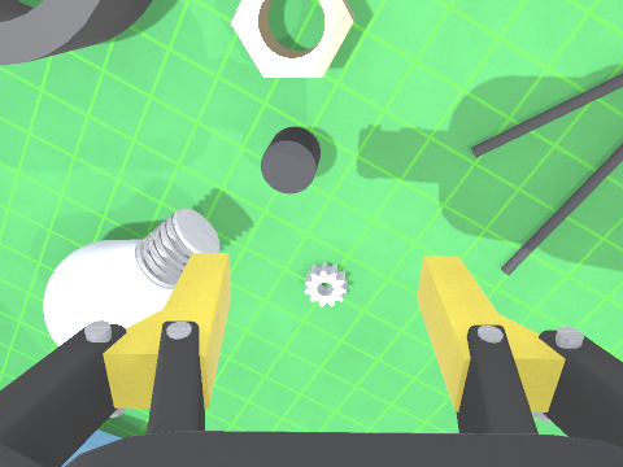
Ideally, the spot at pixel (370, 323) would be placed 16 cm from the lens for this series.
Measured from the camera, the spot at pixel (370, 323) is 27 cm away.
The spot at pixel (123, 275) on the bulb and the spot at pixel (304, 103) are 10 cm apart.
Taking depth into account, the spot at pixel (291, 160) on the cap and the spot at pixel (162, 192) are 7 cm apart.
